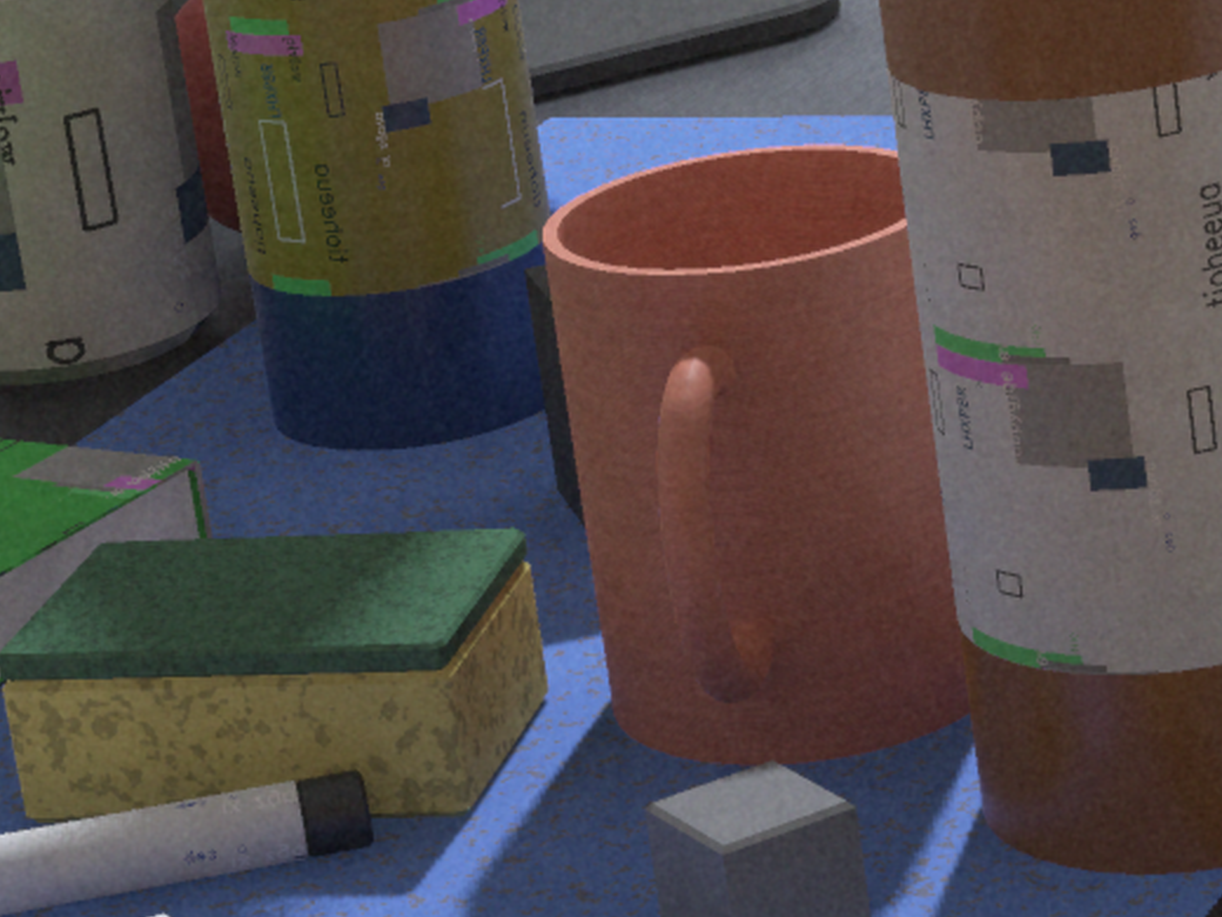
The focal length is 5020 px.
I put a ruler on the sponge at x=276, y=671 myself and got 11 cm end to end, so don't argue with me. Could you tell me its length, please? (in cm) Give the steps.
True span ≈ 11.0 cm (as stated)
No estimate is needed, so the answer is 11.0 cm.
